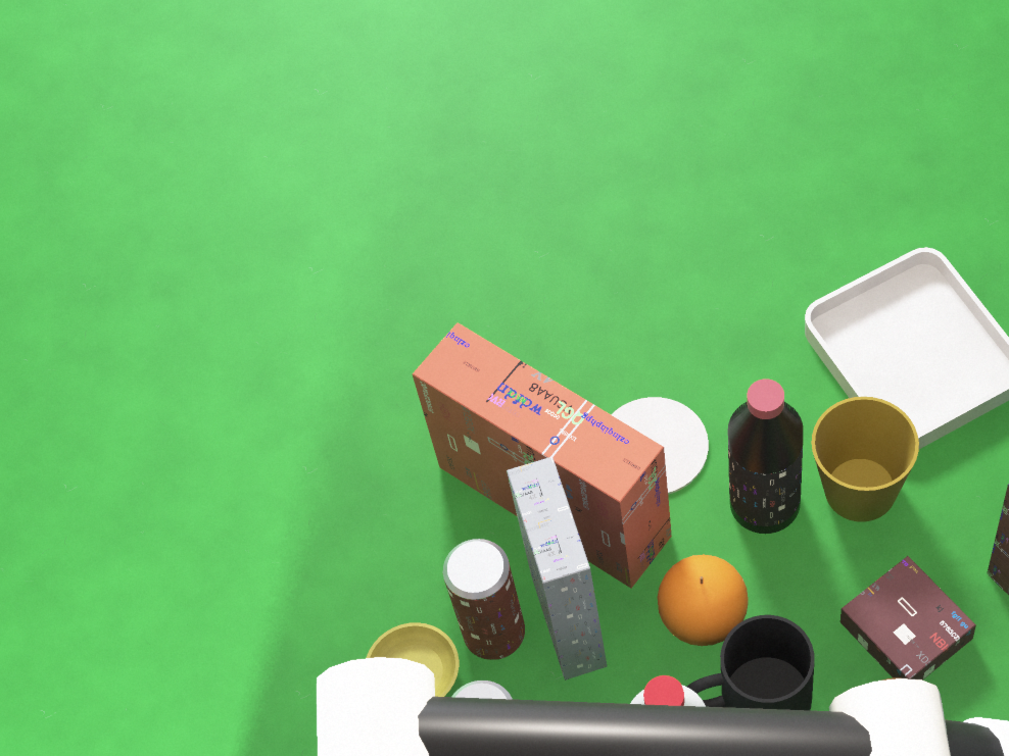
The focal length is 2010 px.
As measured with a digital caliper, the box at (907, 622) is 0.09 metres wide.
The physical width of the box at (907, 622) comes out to 0.09 metres.
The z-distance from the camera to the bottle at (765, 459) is 1.65 metres.
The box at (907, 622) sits 1.69 metres from the camera.
